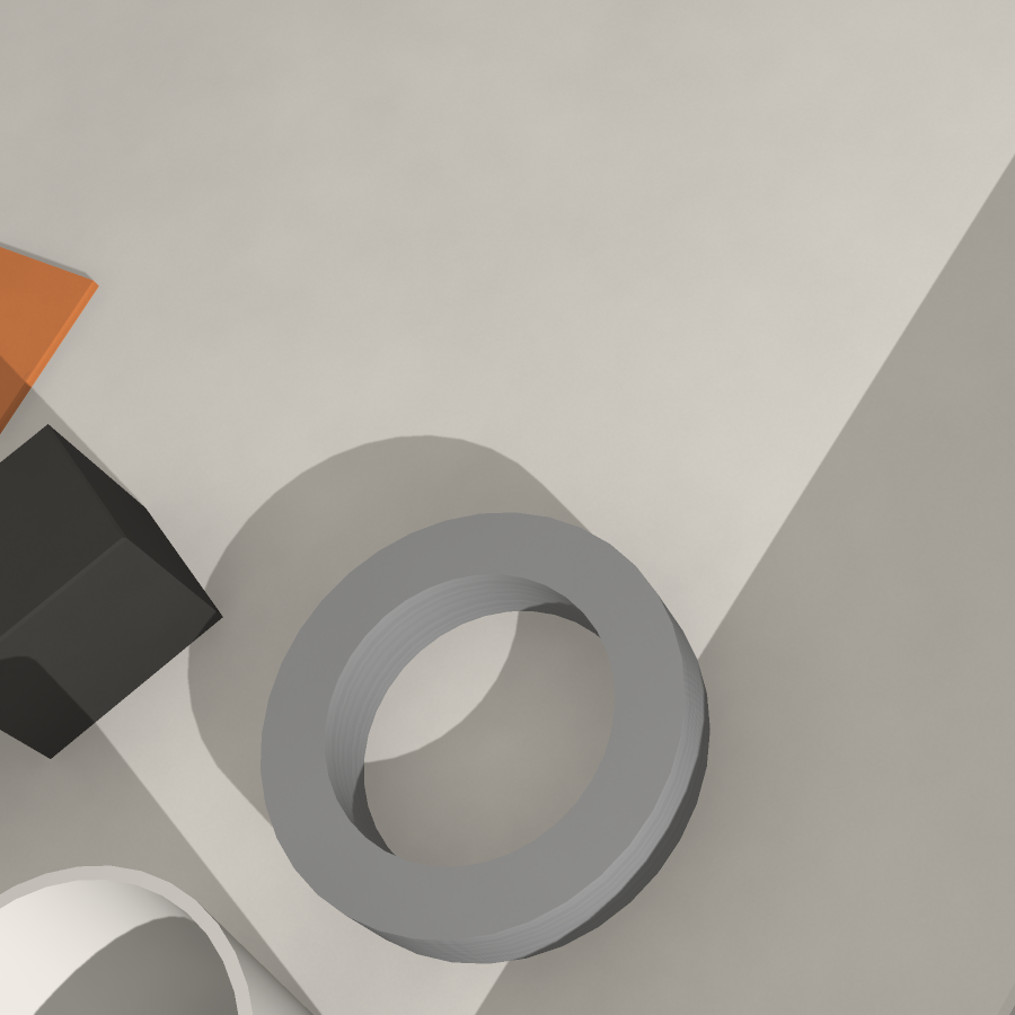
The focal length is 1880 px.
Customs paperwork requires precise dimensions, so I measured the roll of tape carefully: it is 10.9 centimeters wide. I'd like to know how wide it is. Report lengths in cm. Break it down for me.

Real span = 10.9 cm (from the question)
Answer: 10.9 cm
